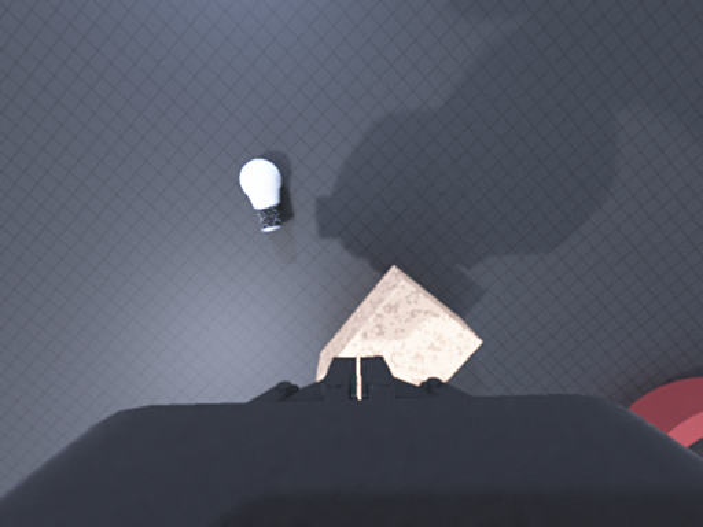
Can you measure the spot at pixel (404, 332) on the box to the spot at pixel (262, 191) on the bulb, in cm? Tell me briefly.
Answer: Roughly 9.4 cm.
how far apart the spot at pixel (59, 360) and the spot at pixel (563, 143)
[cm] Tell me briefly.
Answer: Just about 30.1 cm.
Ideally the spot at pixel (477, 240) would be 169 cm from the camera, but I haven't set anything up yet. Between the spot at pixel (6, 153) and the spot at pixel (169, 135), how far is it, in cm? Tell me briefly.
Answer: Looks like 8.4 cm.
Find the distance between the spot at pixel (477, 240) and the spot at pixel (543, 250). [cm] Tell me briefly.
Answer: They're about 3.7 cm apart.
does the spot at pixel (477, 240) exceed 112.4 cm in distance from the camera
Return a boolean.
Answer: false
